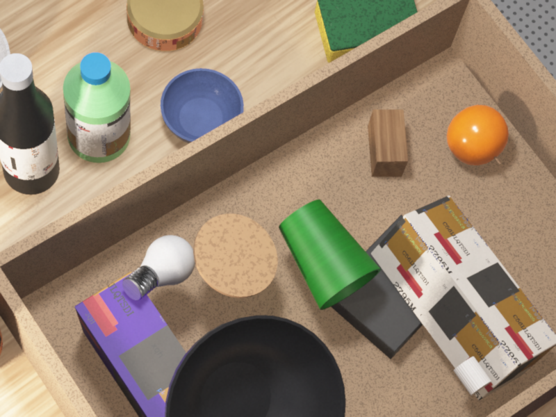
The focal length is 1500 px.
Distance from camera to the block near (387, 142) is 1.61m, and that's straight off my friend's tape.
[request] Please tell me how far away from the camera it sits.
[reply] The depth is 1.61m.
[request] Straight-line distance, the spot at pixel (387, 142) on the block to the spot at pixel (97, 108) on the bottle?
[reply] 0.32m
